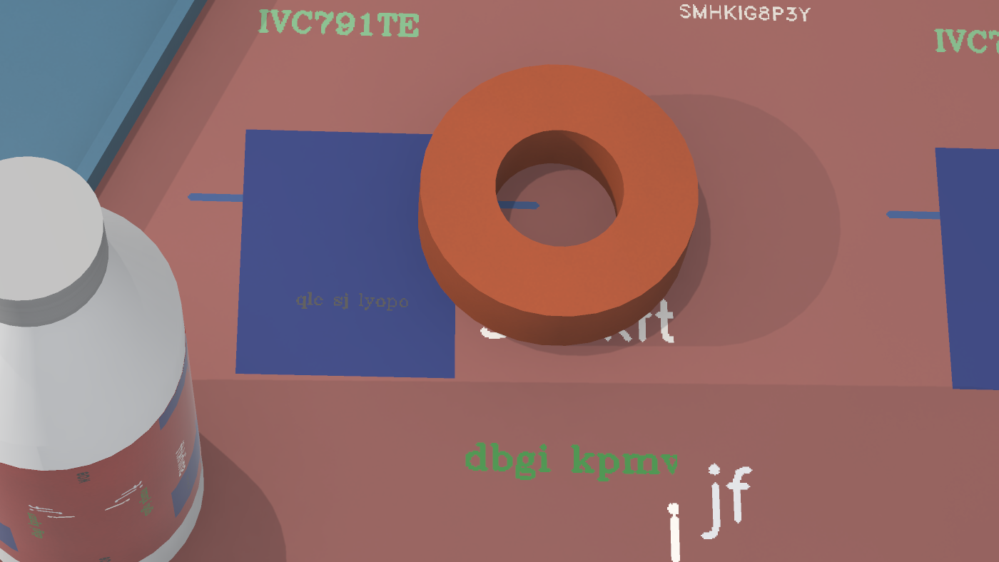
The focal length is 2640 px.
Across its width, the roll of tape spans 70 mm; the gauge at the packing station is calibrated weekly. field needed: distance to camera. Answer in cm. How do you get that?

True size = 7.0 cm (as stated)
Endpoints: (420, 178), (692, 231)
Size in the image = √((692 - 420)² + (231 - 178)²) = 277 px
Distance from the camera = focal length · true size / size in the image = 2640 · 7.0 / 277 = 66.7 cm
